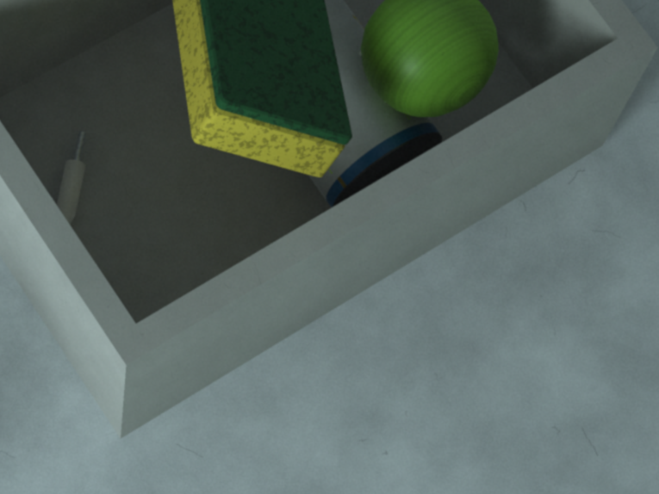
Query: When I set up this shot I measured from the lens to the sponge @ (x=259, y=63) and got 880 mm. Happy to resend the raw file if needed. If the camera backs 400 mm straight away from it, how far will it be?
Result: 1280 mm.
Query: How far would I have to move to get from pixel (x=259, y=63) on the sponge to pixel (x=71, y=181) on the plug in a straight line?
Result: Around 128 mm.
